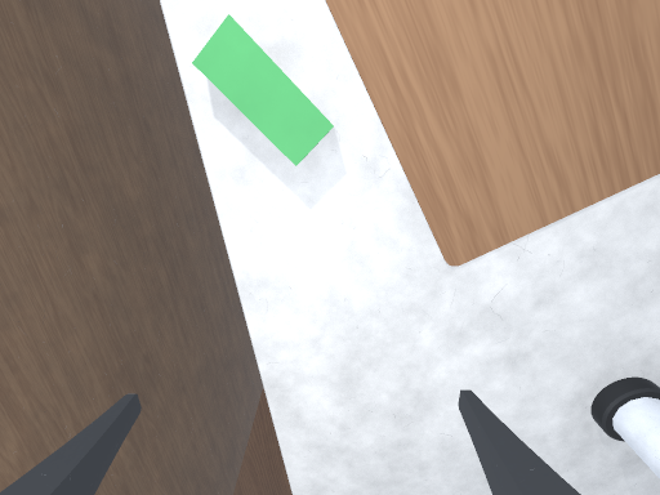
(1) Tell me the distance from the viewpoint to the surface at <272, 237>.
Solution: Close to 383 millimeters.
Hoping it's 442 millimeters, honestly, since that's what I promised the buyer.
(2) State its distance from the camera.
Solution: It's roughly 383 millimeters from the lens.
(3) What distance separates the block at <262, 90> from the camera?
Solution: 303 millimeters.
